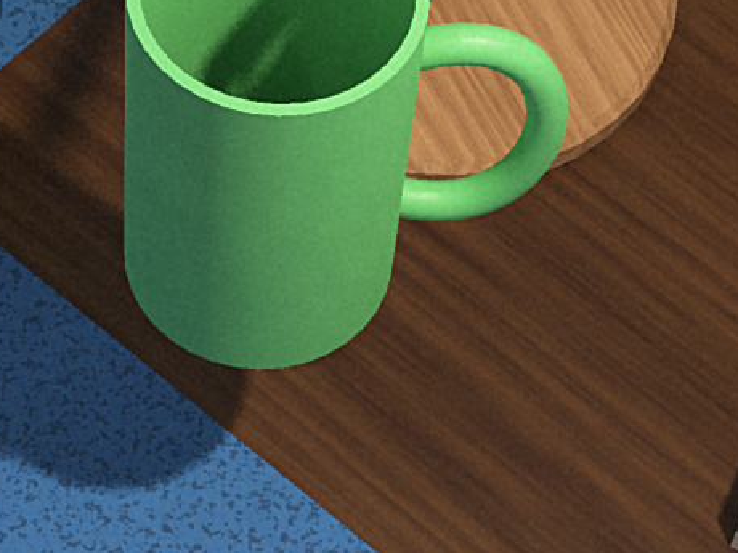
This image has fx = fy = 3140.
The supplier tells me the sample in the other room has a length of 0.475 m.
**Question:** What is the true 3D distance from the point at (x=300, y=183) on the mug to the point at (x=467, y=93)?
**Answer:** 0.239 m.

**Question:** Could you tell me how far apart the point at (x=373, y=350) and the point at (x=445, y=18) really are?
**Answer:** 0.111 m.

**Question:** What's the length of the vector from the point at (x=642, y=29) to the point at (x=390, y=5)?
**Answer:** 0.243 m.

